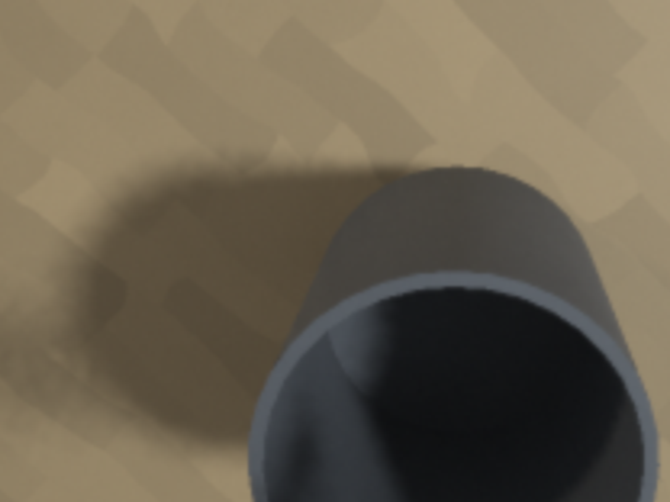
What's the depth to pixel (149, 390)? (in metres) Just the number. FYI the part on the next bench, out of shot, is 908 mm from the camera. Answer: 0.338
